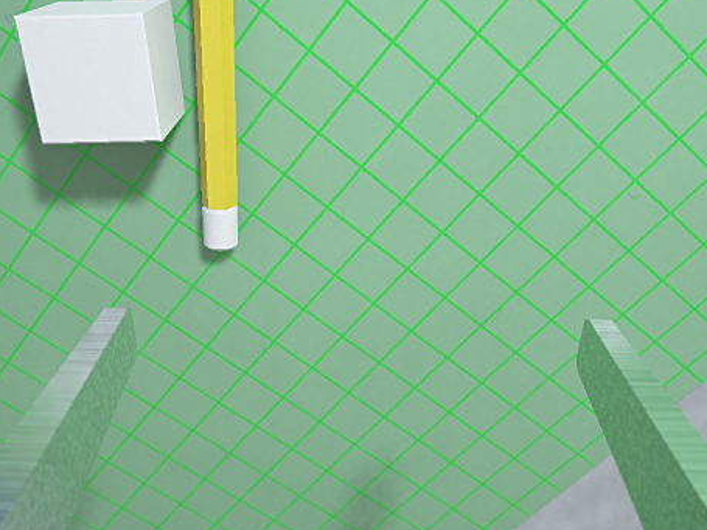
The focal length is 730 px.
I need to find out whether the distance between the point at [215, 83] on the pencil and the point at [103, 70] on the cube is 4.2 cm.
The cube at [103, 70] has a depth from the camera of 17.2 cm.
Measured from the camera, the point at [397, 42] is 19.7 cm away.
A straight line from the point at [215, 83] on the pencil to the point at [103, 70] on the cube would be 3 cm long.
